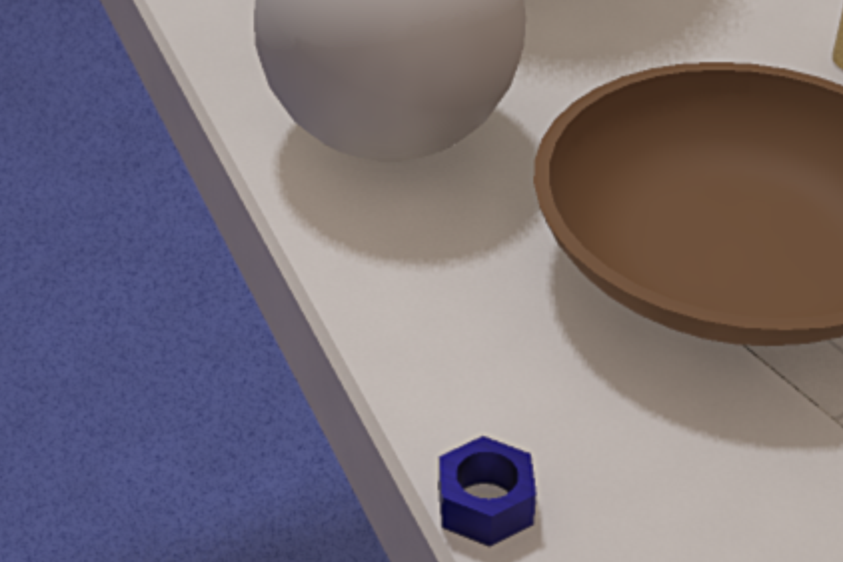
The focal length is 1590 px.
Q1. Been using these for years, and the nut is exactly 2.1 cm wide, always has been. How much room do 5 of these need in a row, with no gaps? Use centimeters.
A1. 10.5 centimetres

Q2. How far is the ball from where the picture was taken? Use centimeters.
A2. 38.8 centimetres

